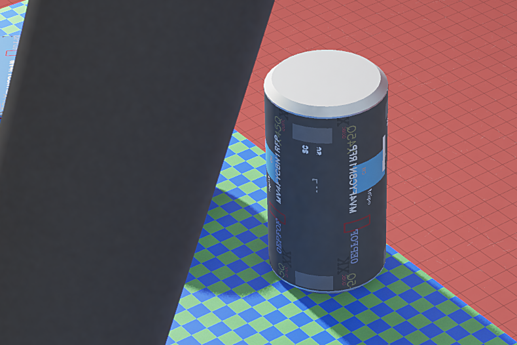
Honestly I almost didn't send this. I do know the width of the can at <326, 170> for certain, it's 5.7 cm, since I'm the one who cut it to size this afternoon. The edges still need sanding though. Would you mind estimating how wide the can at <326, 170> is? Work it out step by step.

True size ≈ 5.7 cm, as given
There's nothing to calculate: the width is 5.7 cm.
